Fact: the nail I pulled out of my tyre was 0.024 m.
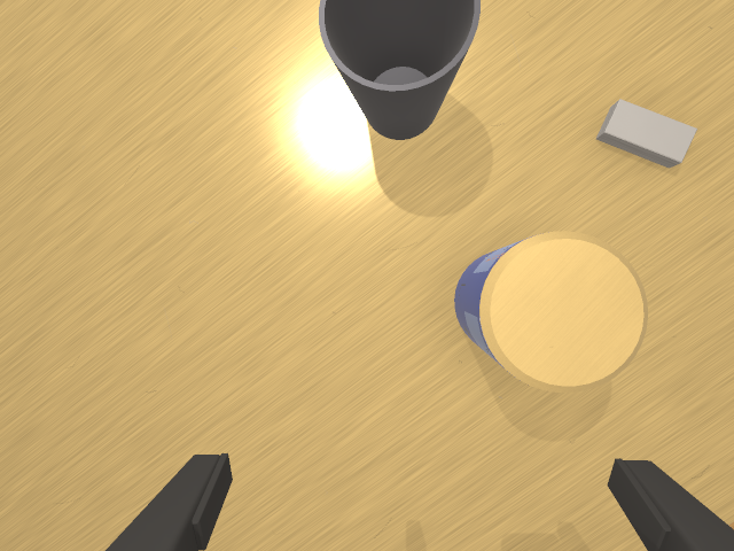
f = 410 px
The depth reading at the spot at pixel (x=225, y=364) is 0.31 m.
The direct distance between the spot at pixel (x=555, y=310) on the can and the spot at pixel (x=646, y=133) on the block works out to 0.175 m.
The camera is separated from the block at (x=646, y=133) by 0.271 m.
